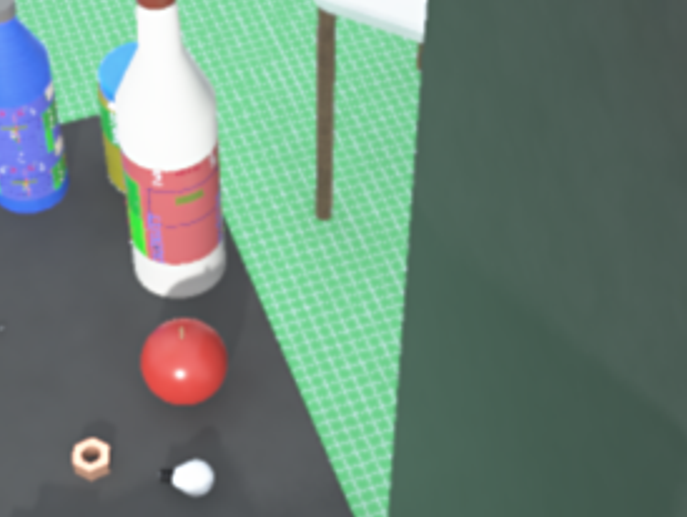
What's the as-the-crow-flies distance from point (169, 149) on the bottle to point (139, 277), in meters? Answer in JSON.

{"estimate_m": 0.17}

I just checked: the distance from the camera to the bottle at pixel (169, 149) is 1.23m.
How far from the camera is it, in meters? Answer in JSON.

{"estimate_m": 1.23}

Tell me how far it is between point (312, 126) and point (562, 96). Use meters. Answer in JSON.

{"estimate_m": 1.48}

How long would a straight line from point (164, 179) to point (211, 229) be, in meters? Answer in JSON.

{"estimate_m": 0.08}

